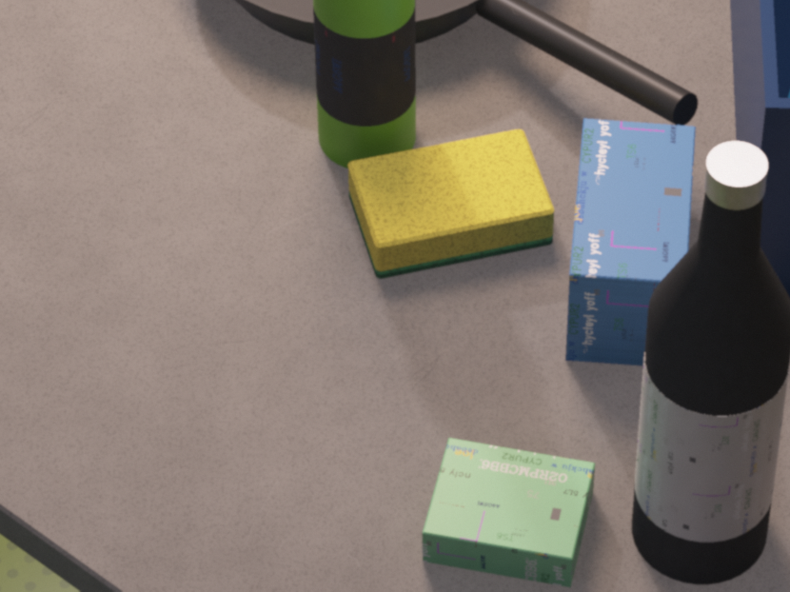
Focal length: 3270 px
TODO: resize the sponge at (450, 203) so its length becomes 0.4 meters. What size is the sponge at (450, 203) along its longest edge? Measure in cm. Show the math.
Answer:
Distance from the camera ~ 194.0 cm
Endpoints: (357, 221), (543, 184)
Size in pixels = sqrt((543 - 357)**2 + (221 - 184)**2) = 190 px
Physical size = distance from the camera * size in pixels / focal length = 194.0 * 190 / 3270 = 11.3 cm
